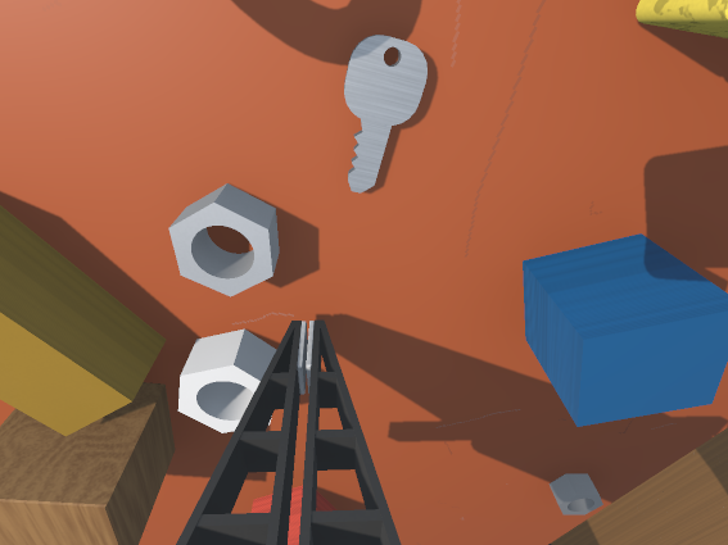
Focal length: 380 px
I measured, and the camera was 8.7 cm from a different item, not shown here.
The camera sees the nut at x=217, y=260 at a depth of 10.9 cm.
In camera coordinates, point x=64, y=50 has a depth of 8.3 cm.
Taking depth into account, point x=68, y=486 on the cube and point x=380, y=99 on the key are 14.3 cm apart.
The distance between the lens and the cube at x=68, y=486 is 11.2 cm.
